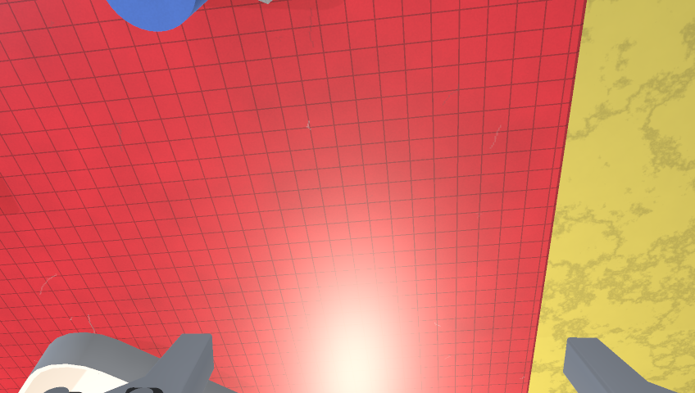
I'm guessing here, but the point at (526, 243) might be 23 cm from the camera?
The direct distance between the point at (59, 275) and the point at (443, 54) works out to 25.1 cm.
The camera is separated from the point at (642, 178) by 118 cm.
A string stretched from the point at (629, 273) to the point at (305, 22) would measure 142 cm.
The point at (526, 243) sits 27 cm from the camera.
